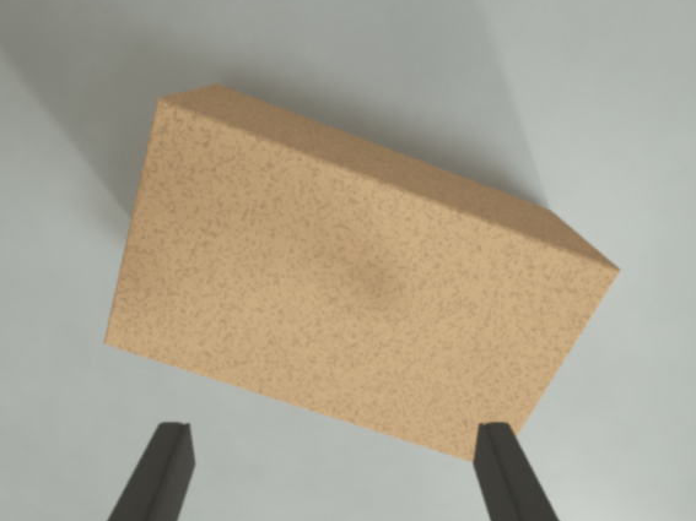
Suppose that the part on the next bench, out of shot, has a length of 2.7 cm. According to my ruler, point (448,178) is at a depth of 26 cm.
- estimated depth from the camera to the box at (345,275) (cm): 21.3
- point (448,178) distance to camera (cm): 26
